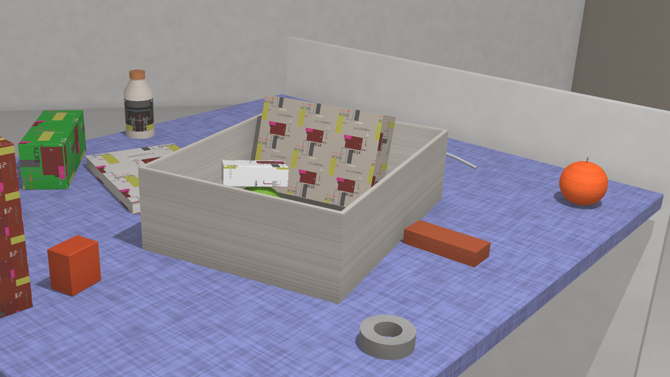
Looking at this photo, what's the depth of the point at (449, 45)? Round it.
That's 4.45 meters.

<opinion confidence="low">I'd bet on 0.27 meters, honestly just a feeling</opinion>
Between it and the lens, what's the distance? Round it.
That's 4.45 meters.

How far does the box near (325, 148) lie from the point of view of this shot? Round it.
I'd estimate 1.17 meters.

